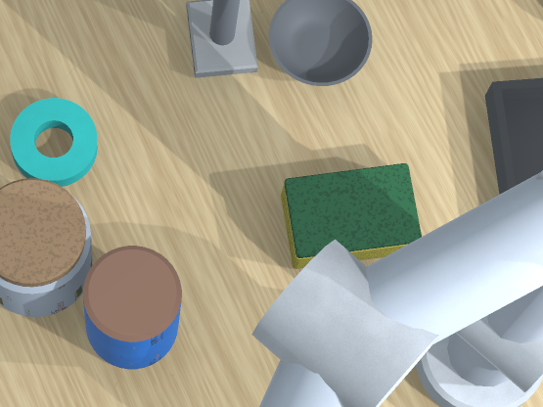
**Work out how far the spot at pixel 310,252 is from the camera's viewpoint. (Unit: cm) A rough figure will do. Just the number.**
151

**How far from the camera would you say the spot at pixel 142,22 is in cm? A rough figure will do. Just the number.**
160

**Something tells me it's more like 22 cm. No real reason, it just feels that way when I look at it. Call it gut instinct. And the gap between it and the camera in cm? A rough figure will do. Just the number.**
160

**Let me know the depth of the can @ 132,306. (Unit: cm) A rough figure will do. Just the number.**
142

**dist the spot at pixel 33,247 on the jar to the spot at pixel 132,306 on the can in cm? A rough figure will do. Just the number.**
9

